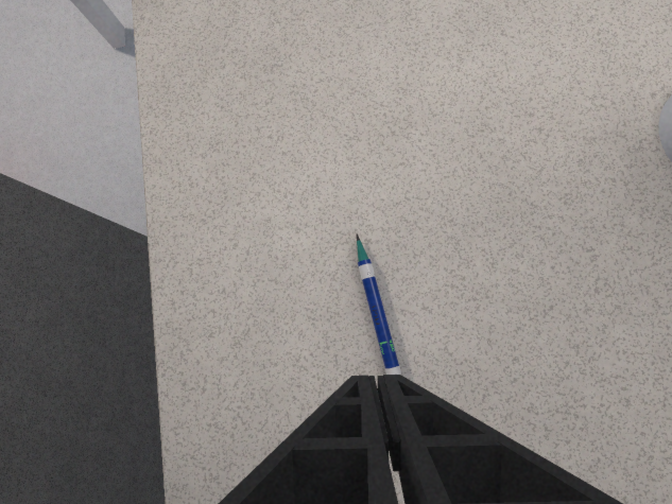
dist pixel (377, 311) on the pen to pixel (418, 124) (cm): 14
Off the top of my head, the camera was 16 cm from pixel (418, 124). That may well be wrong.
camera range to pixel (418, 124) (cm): 27
